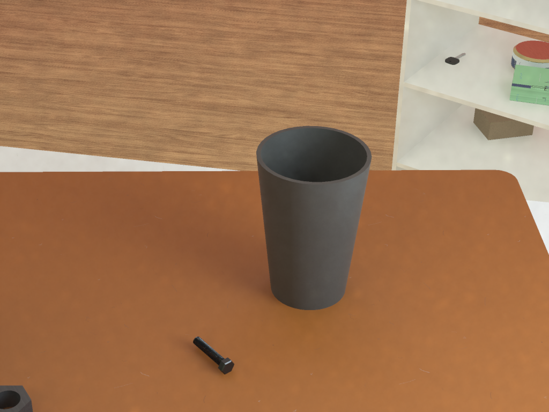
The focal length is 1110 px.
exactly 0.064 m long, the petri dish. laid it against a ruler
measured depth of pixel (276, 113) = 2.476 m
